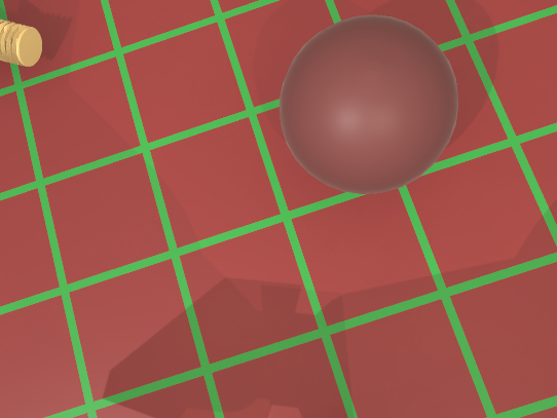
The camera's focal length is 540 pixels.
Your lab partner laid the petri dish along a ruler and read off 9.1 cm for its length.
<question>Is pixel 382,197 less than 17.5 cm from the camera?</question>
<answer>yes</answer>
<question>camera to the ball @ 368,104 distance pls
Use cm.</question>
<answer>around 11.3 cm</answer>
